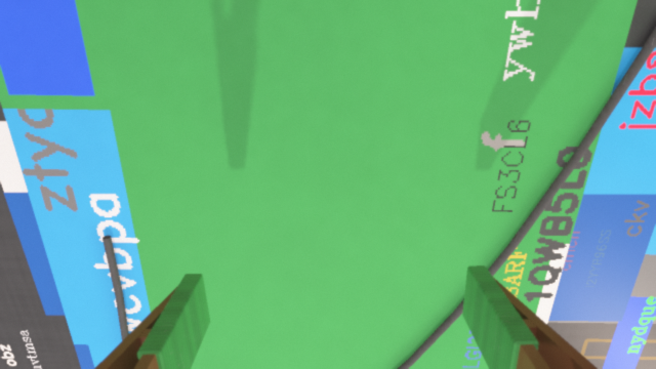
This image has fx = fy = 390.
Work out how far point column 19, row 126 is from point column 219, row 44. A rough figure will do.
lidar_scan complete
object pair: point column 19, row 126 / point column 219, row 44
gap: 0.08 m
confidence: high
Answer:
0.08 m
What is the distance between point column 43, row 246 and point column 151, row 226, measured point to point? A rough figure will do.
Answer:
0.05 m
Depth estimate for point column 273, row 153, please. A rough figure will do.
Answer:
0.14 m
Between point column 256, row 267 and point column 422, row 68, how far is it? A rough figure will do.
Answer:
0.1 m
